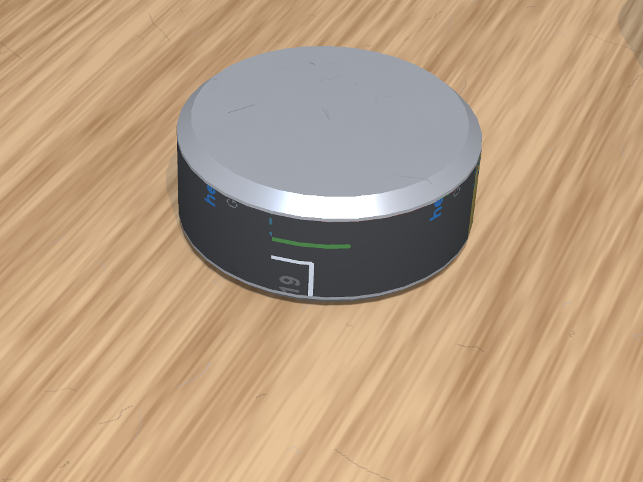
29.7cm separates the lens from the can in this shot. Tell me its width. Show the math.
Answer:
Depth: about 29.7 cm (given)
Endpoints: (177, 173), (478, 173)
Span in the image = 478 - 177 = 301 px
Focal length: about 1500 px
True span = depth * span in the image / focal length = 29.7 * 301 / 1500 = 6.0 cm
